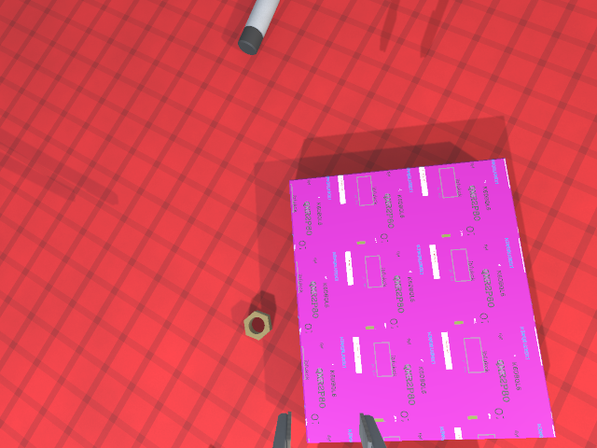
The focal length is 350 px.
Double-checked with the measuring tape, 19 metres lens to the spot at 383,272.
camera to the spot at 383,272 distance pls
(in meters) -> It looks closer to 0.208 metres, so I'd double-check that 19 metres.
